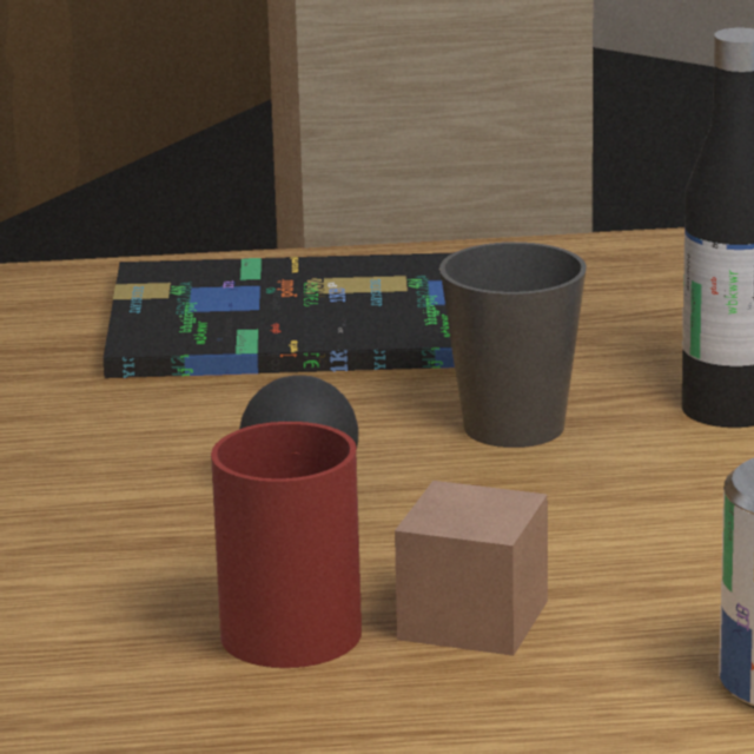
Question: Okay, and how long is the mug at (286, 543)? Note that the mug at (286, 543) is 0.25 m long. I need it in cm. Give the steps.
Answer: Real span = 25.0 cm (as stated)
No estimate is needed, so the answer is 25.0 cm.
